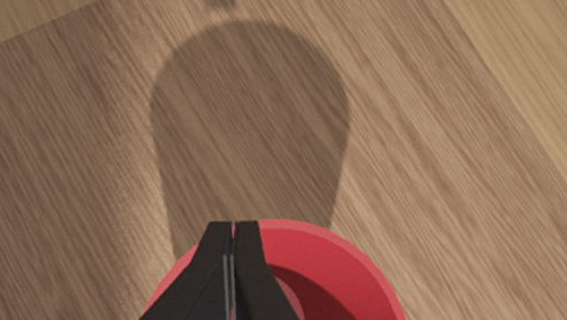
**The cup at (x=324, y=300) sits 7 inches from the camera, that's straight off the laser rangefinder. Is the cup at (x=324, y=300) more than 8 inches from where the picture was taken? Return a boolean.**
false

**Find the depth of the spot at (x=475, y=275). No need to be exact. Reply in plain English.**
The camera is 9 inches from the spot at (x=475, y=275).

